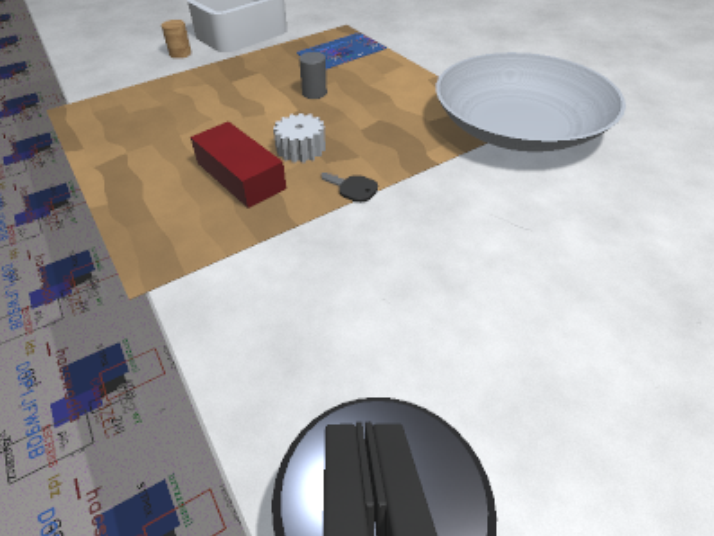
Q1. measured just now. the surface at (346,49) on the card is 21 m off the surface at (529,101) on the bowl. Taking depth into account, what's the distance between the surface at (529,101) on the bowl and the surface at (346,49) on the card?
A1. I think there's been a mix-up: it looks like 20.9 centimeters, not 21 m.

